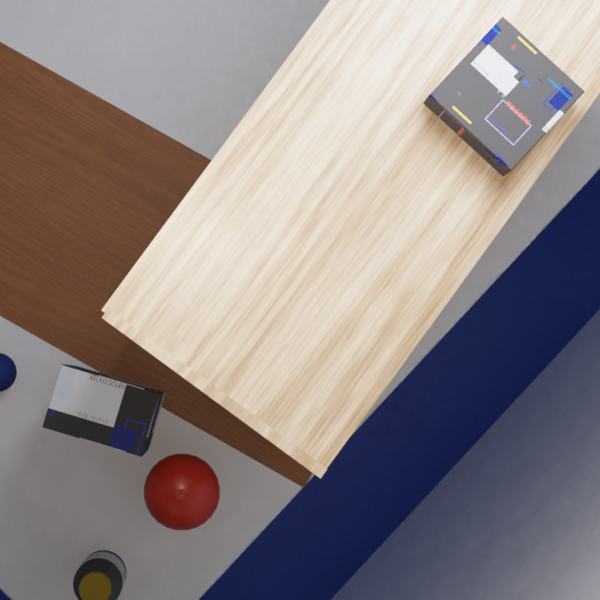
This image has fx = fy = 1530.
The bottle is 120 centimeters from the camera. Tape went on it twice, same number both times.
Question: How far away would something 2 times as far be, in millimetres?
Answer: 2400 mm.

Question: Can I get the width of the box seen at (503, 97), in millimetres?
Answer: 66 mm.

